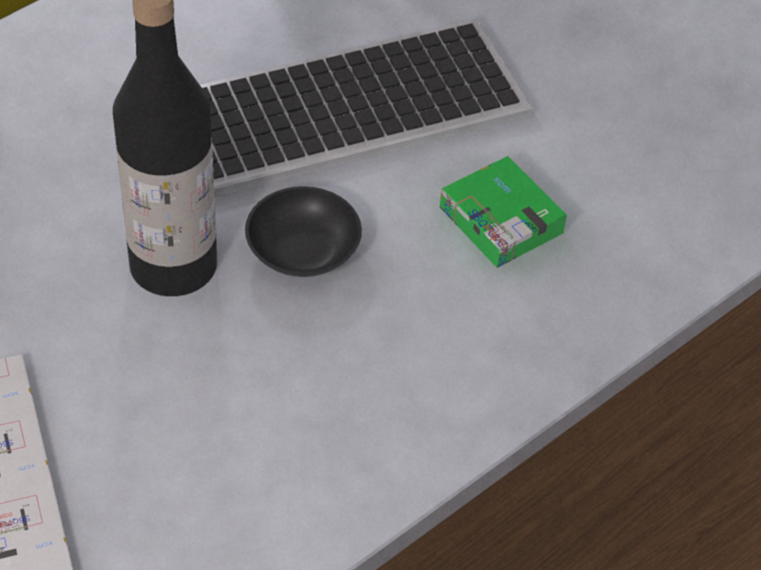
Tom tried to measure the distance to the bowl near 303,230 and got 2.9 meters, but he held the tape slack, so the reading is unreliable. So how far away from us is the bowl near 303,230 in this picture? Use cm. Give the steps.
Physical span ≈ 9.9 cm
Edge pixels: (245, 231), (361, 231)
Apparent span = 361 - 245 = 116 px
Focal length ≈ 1700 px
Depth = focal length * physical span / apparent span = 1700 * 9.9 / 116 = 145.1 cm
